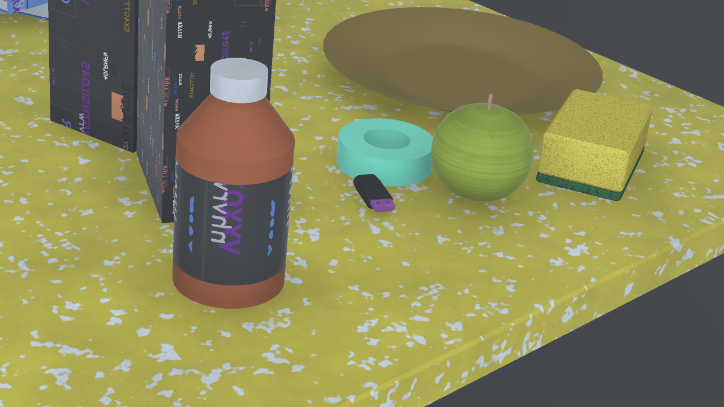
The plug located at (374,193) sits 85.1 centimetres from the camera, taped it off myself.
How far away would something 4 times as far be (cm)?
340.4

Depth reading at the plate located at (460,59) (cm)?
108.3

